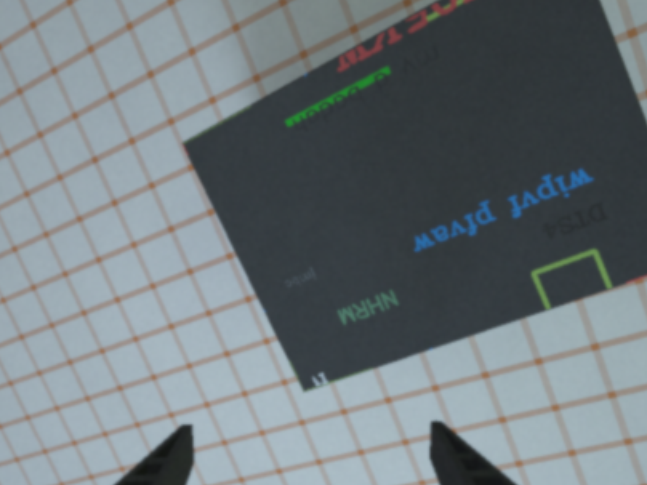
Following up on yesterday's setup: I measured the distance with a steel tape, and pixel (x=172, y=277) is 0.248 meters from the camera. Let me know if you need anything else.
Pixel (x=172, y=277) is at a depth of 0.248 meters.
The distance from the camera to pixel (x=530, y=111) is 0.116 meters.
